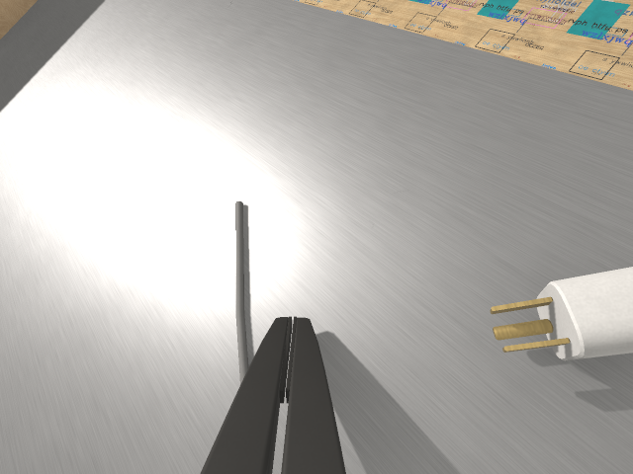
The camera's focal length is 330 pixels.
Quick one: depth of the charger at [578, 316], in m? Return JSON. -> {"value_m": 0.093}
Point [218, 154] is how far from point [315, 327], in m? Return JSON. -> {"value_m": 0.143}
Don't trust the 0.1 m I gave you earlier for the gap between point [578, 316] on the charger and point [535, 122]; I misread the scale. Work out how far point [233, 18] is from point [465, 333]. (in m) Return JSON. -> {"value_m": 0.312}
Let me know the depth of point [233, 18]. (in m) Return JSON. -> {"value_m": 0.294}
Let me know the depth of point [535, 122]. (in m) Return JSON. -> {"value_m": 0.156}
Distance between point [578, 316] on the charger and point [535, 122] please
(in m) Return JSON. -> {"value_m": 0.102}
